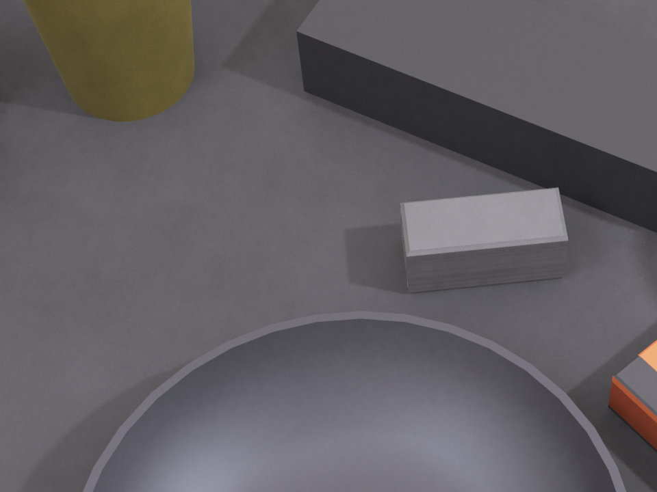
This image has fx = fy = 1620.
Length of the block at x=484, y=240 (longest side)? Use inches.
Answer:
Approximately 2.2 in
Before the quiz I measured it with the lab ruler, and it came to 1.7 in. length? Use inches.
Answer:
1.7 in
